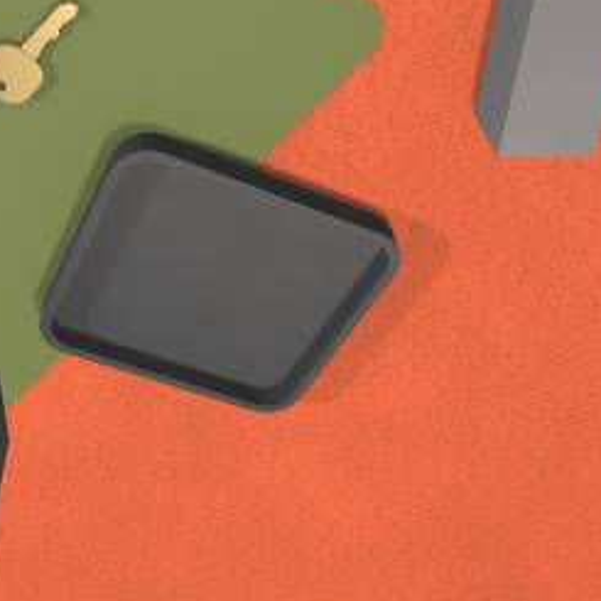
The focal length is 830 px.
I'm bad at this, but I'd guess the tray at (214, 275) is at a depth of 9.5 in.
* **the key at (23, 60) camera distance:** 9.7 in.
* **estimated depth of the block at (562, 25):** 9.4 in.
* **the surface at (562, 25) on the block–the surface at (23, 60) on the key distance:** 6.3 in.
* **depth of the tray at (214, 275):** 12.4 in.
